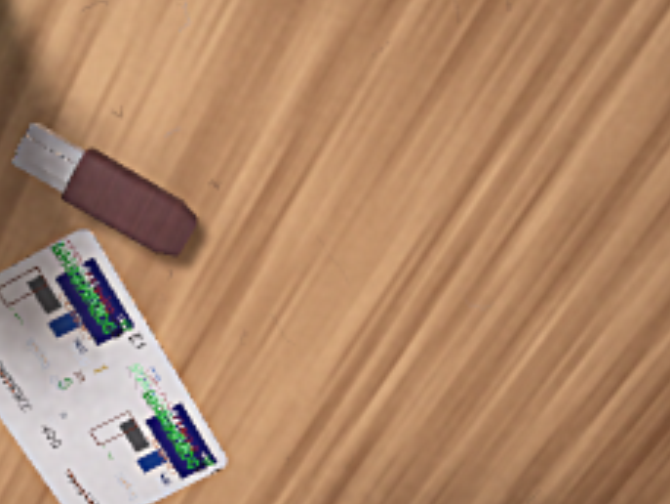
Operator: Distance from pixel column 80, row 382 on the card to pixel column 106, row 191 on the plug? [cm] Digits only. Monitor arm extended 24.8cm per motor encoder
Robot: 6.1
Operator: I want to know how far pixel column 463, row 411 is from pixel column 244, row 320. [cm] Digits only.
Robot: 7.6
